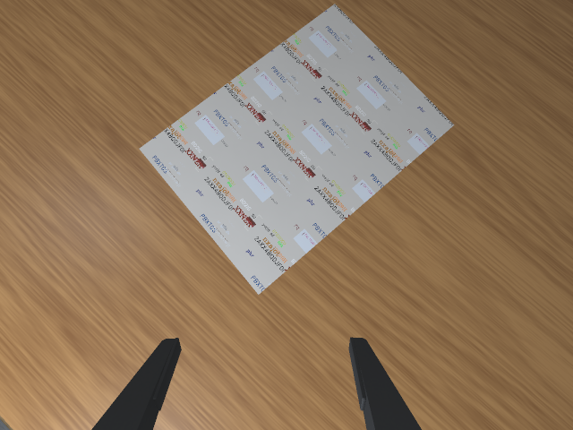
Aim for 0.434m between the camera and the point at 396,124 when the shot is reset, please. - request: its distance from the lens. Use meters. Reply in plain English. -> The range from the camera to the point at 396,124 is 0.373m.
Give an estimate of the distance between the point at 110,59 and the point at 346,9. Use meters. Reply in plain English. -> Straight-line distance, the point at 110,59 to the point at 346,9: 0.293m.
